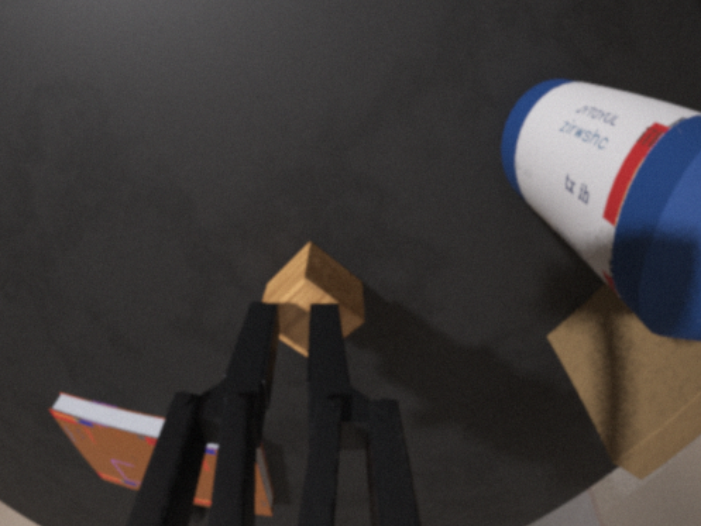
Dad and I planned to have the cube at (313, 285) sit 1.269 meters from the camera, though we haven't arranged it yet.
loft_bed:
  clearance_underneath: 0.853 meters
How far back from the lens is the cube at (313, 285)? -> 0.142 meters
